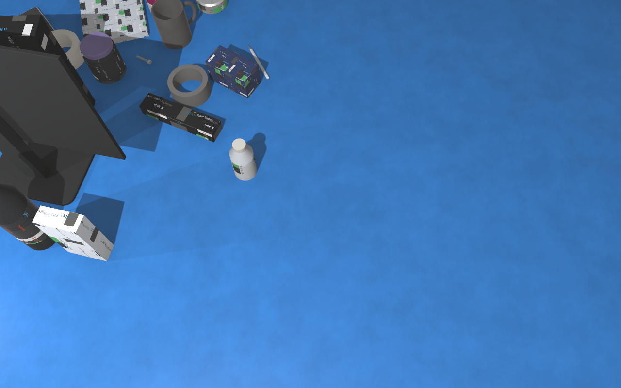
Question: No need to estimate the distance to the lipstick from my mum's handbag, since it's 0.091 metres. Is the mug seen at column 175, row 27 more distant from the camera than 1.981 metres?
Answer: no

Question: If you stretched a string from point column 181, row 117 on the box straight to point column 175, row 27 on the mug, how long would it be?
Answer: approx. 0.255 metres

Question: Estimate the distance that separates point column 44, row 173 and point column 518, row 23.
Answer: approx. 1.291 metres

